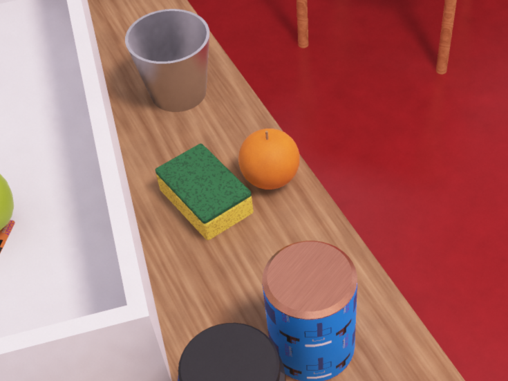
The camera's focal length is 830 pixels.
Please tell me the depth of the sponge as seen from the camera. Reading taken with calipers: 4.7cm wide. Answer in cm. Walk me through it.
True size = 4.7 cm, as given
Endpoints: (181, 212), (227, 169)
Size in the image = sqrt((227 - 181)^2 + (212 - 169)^2) = 63 px
Depth = focal length * true size / size in the image = 830 * 4.7 / 63 = 61.9 cm
